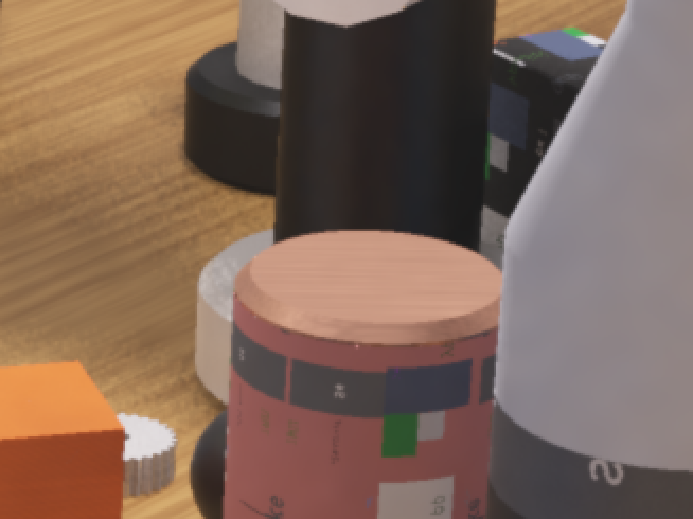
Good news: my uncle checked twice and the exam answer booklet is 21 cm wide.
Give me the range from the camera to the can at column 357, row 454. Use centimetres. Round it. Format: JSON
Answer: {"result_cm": 103}
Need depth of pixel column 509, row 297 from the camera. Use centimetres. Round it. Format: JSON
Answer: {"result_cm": 87}
